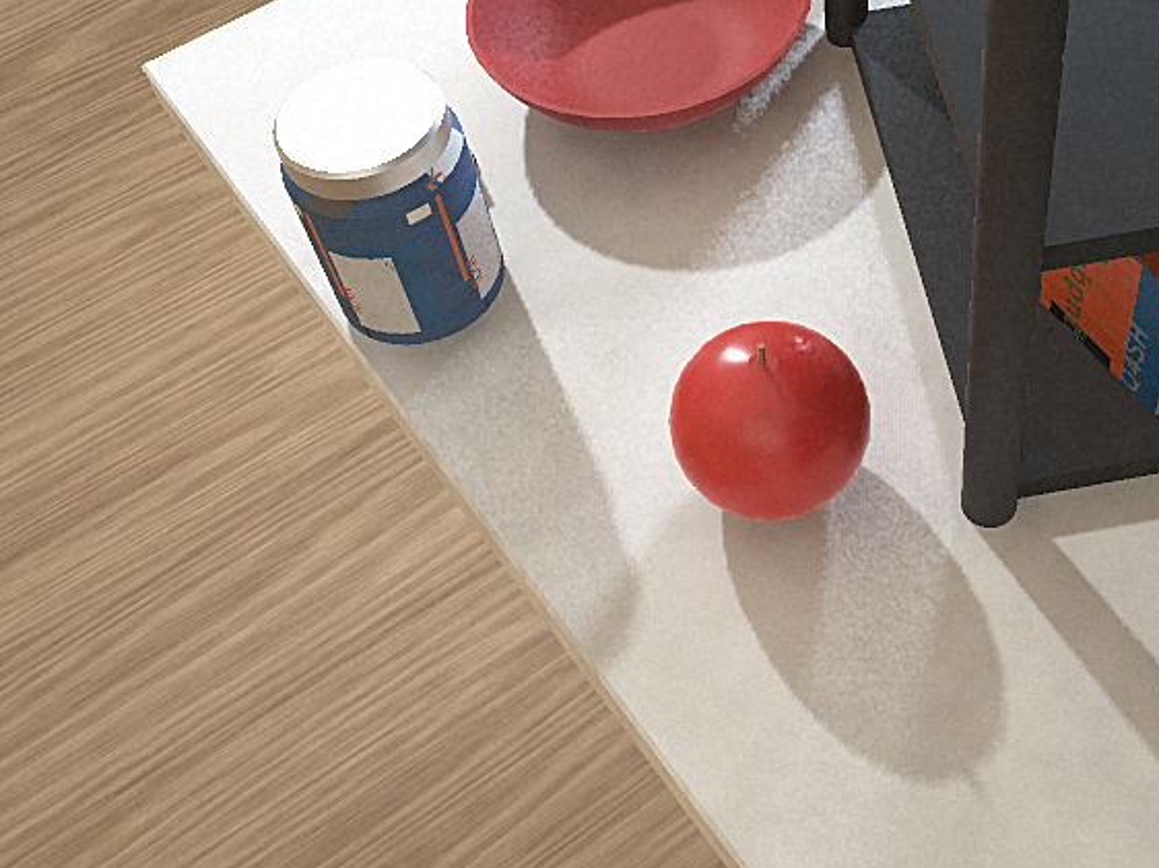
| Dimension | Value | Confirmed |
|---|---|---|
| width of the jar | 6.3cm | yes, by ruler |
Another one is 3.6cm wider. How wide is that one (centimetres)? 9.9cm
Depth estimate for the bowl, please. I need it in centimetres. approx. 69cm
